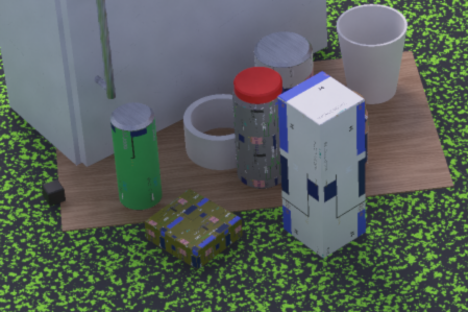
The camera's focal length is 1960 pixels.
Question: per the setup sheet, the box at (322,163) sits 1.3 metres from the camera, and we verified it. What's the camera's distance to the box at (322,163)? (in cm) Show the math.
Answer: Depth ≈ 130.0 cm (as stated)
No estimate is needed, so the answer is 130.0 cm.
